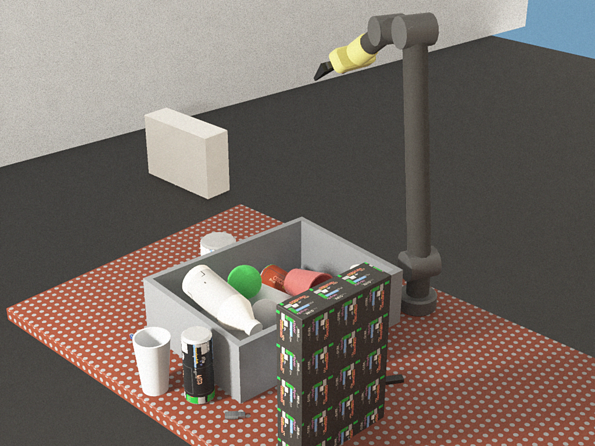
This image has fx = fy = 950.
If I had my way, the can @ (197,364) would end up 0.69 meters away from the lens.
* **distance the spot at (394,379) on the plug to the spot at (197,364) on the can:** 0.36 meters.
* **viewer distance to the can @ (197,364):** 1.62 meters.
